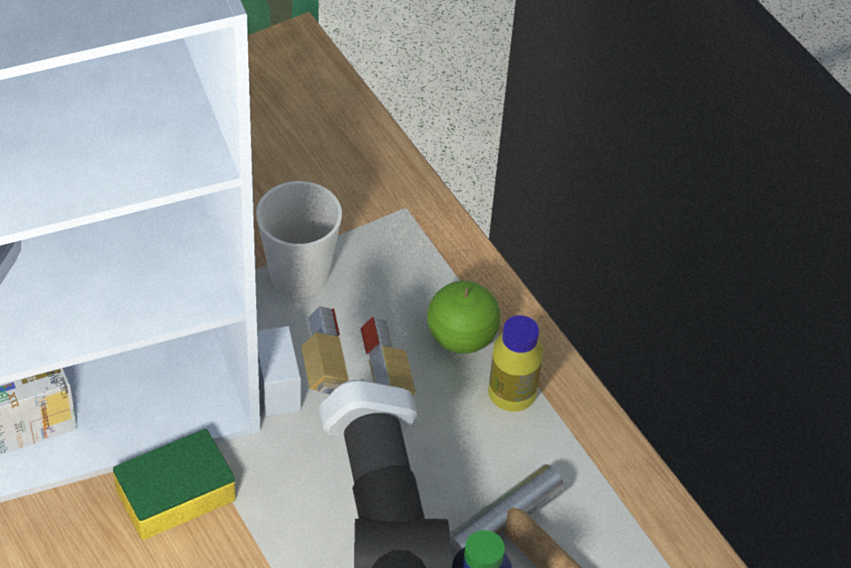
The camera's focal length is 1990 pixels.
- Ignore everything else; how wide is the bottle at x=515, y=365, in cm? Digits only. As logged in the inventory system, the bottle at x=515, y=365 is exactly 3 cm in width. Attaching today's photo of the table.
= 3
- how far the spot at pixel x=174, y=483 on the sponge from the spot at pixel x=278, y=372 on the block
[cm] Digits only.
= 10
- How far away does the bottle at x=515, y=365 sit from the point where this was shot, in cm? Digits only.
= 121
